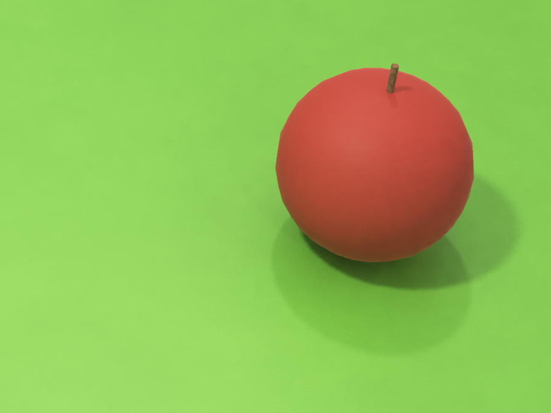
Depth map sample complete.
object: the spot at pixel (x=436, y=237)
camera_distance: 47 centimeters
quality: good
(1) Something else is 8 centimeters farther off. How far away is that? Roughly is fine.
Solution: 55 centimeters
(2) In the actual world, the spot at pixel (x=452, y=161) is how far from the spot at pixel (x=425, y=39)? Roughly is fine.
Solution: About 13 centimeters
